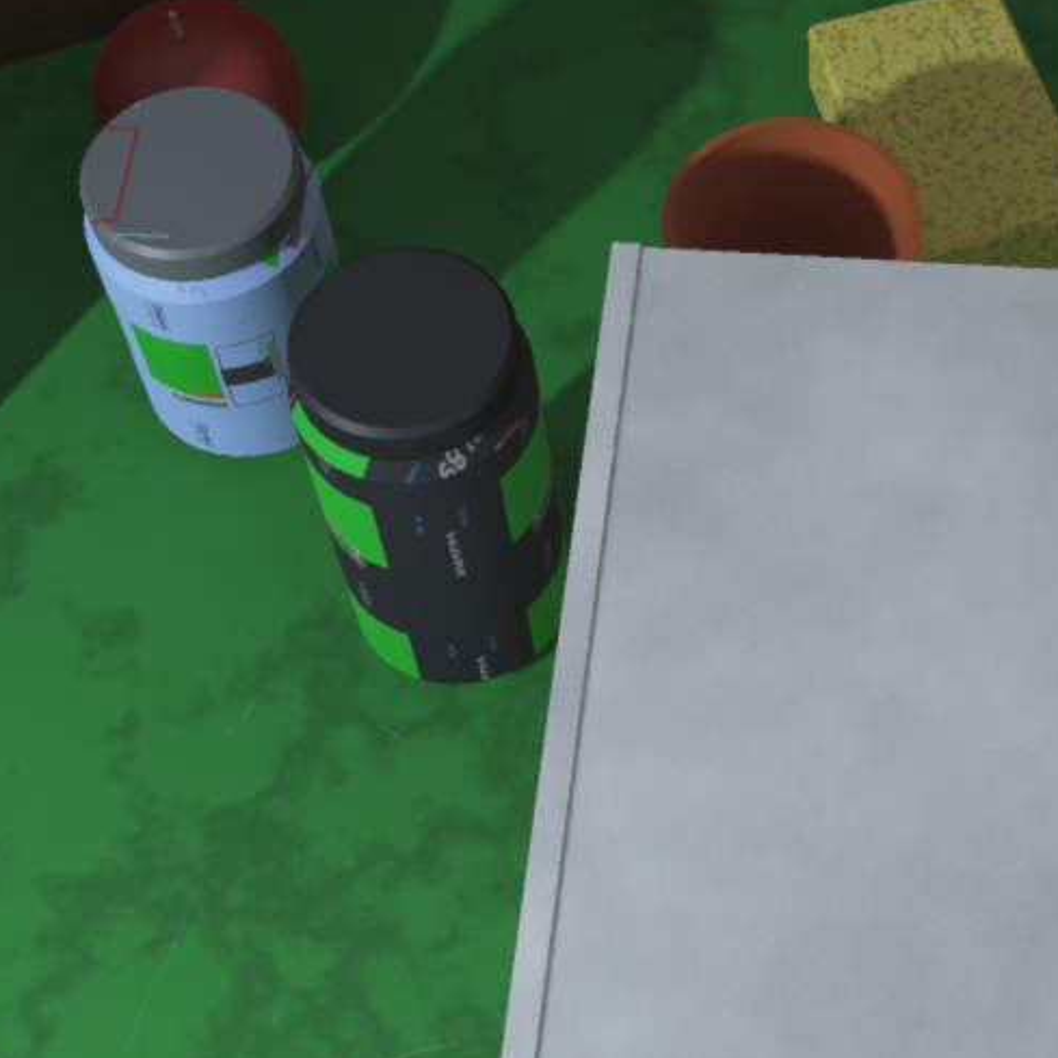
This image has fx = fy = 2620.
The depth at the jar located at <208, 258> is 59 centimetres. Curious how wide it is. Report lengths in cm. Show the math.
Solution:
Depth ≈ 59.0 cm (given)
Edges: (114, 307), (331, 234)
Size in pixels = √((331 - 114)² + (307 - 234)²) = 229 px
True size = depth × size in pixels / focal length = 59.0 × 229 / 2620 = 5.2 cm
